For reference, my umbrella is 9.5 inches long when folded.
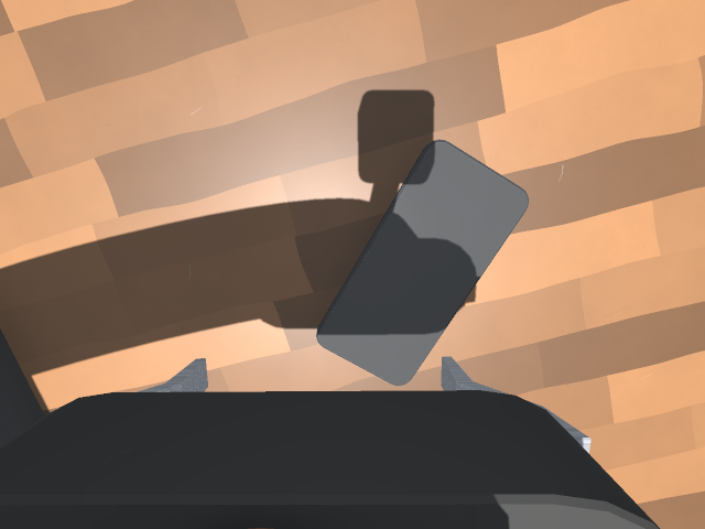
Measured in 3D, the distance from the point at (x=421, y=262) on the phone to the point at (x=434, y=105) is 3.6 inches.
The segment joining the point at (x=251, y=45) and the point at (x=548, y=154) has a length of 7.1 inches.
